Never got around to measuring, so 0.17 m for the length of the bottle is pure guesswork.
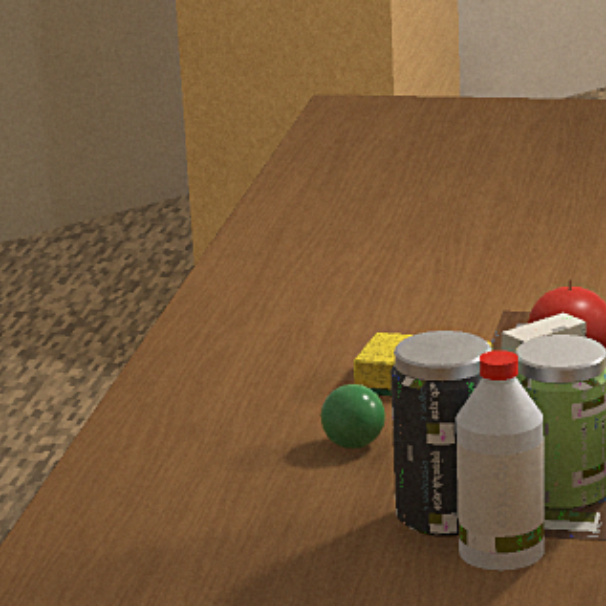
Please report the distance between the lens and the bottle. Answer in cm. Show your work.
Actual span ≈ 17.4 cm
Endpoints: (500, 350), (500, 568)
Span in pixels = 568 - 350 = 218 px
Focal length ≈ 2420 px
Distance = focal length * actual span / span in pixels = 2420 * 17.4 / 218 = 193.2 cm
